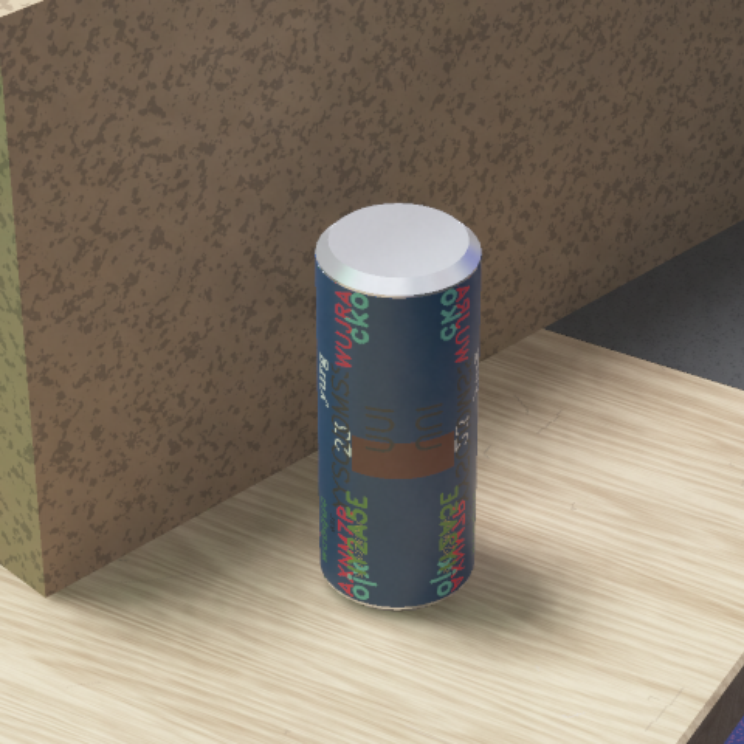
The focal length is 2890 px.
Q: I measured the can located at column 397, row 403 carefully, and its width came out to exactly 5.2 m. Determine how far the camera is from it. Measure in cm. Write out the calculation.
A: 5.2 m can't be right, so I'll go by the picture.
True size ≈ 5.2 cm
Edges: (318, 406), (476, 406)
Size in pixels = 476 - 318 = 158 px
Distance from the camera = focal length · true size / size in pixels = 2890 · 5.2 / 158 = 95.1 cm
